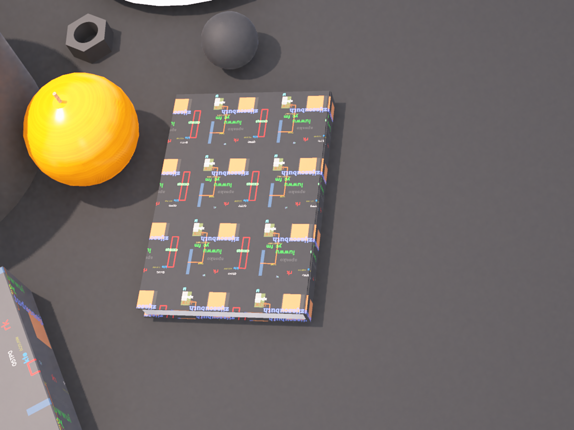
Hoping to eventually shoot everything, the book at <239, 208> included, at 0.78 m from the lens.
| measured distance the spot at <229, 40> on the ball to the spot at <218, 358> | 0.23 m |
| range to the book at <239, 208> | 0.71 m |
